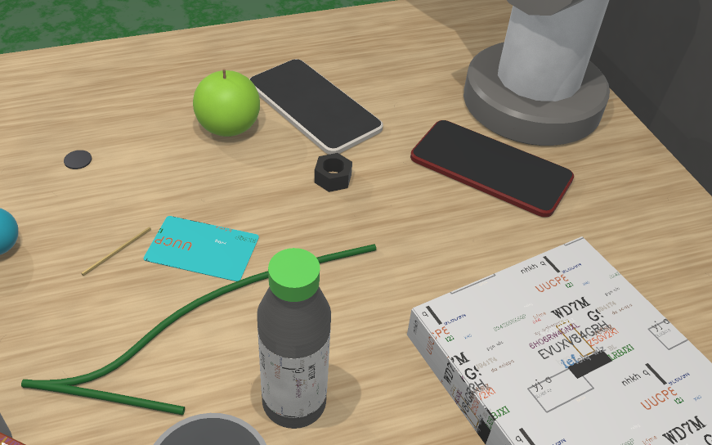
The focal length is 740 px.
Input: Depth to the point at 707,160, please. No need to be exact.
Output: Around 85 cm
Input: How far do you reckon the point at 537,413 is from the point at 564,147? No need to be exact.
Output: Around 33 cm
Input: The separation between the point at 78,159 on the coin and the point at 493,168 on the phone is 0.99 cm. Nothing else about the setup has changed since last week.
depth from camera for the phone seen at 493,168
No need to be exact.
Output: Around 71 cm
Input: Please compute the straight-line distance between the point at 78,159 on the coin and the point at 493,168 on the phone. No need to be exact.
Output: About 39 cm, going by the photo. Is 0.99 cm a typo?
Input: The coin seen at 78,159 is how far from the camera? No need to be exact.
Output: Around 69 cm
